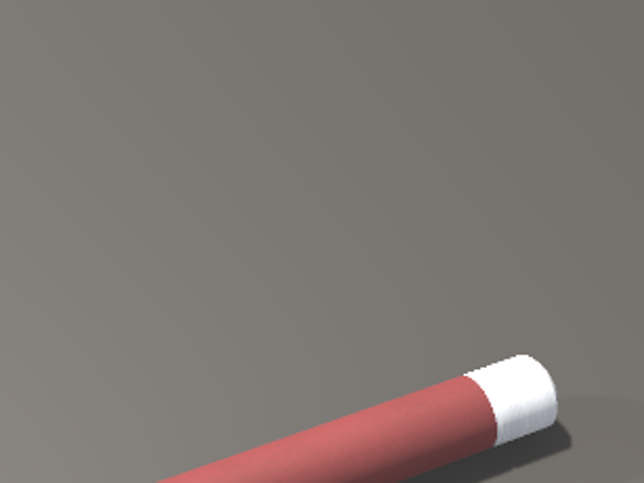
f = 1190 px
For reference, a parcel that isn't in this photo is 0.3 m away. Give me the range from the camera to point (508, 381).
It's about 0.191 m away.

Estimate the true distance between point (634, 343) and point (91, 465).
Around 0.097 m.

